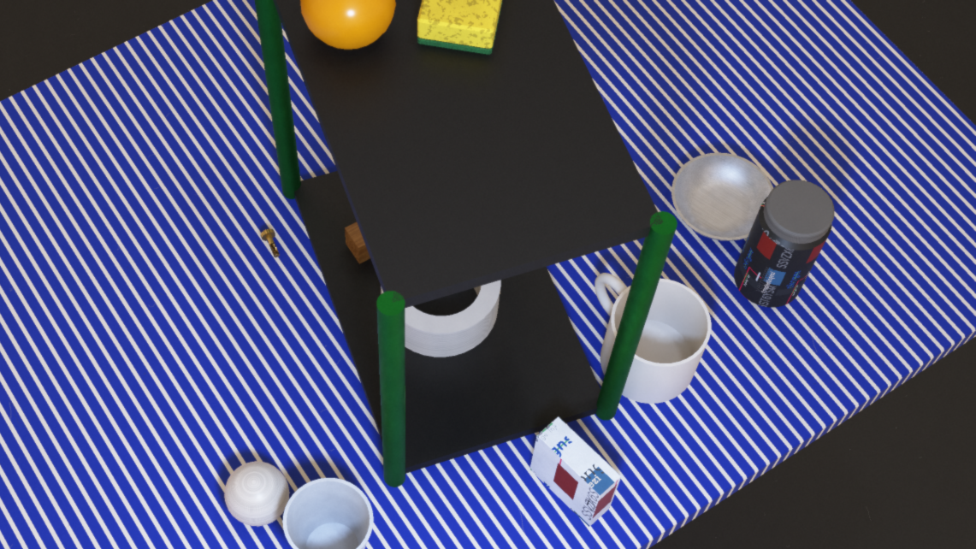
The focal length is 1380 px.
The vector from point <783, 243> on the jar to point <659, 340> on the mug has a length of 0.15 metres.
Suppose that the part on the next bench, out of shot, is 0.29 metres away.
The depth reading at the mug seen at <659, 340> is 1.32 metres.
